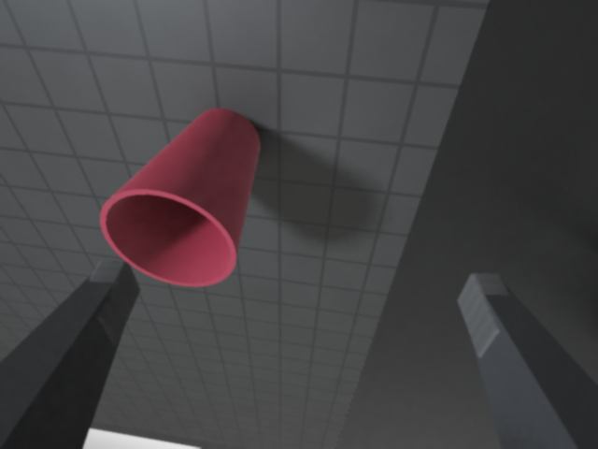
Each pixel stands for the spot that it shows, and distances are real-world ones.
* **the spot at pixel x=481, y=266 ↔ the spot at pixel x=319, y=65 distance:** 1453 millimetres
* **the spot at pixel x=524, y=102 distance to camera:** 1003 millimetres
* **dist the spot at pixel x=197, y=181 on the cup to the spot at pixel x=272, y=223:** 150 millimetres
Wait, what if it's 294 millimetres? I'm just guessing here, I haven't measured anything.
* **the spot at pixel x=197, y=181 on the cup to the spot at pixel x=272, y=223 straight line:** 150 millimetres
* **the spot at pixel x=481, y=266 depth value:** 1461 millimetres
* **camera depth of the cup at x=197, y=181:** 189 millimetres
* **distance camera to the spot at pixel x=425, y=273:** 1540 millimetres
